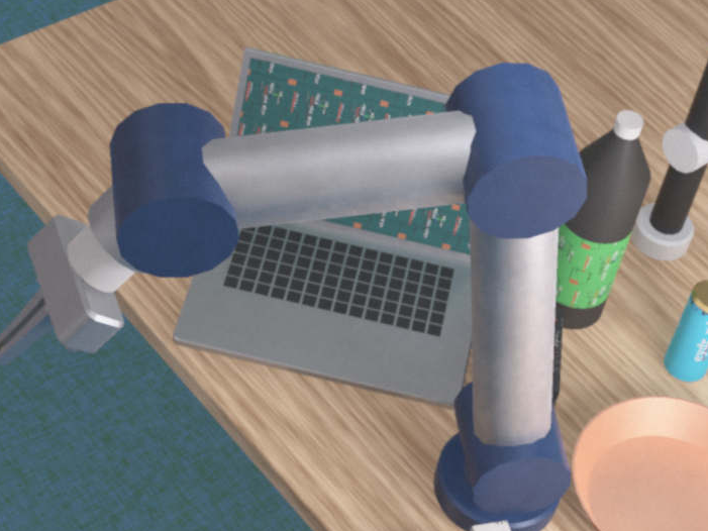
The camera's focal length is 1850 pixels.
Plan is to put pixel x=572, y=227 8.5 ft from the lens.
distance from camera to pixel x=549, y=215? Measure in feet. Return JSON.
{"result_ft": 5.3}
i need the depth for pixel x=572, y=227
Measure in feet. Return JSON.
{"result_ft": 6.9}
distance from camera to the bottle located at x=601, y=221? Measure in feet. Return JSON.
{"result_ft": 6.9}
